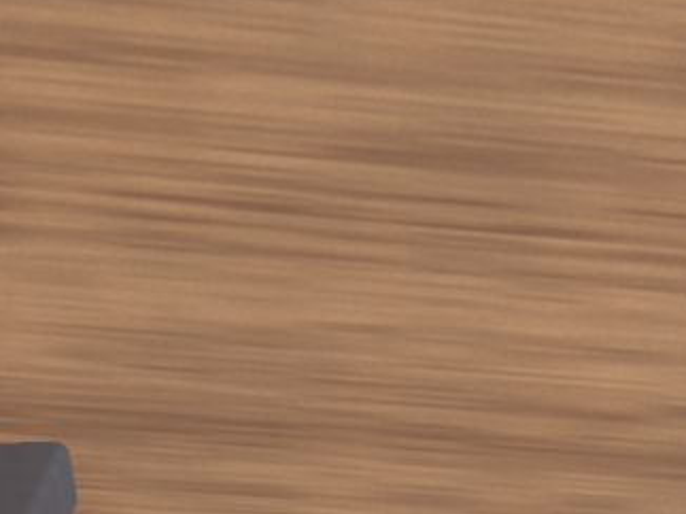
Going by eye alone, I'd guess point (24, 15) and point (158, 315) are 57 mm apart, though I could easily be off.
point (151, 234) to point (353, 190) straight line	32 mm.
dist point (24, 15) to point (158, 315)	51 mm.
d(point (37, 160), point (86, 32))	22 mm.
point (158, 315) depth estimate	181 mm.
